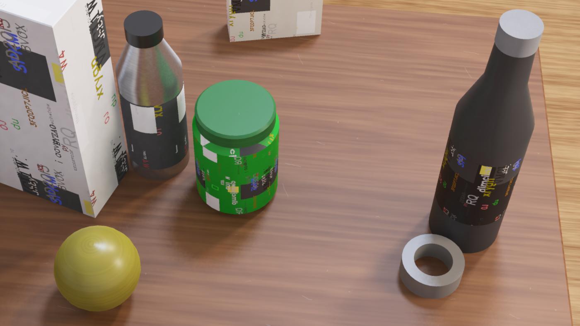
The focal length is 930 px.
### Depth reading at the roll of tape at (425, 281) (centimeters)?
74.7

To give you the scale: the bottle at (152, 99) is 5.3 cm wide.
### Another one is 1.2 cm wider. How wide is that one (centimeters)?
6.5

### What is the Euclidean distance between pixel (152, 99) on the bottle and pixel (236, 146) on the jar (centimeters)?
8

